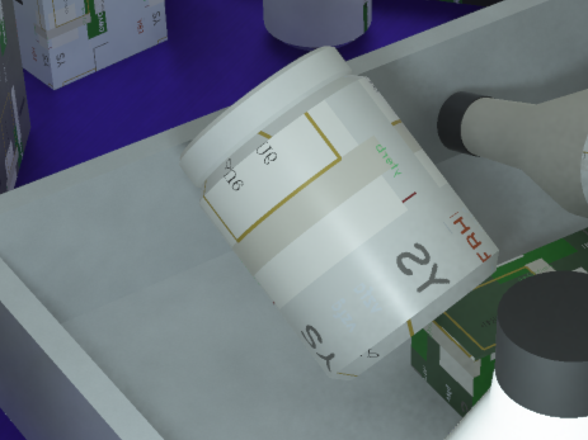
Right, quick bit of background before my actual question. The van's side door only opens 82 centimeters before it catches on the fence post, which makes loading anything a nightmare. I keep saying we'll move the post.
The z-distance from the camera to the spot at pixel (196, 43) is 108 centimeters.
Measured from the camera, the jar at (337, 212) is 74 centimeters away.
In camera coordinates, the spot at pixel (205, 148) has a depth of 76 centimeters.
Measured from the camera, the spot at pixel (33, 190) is 85 centimeters away.
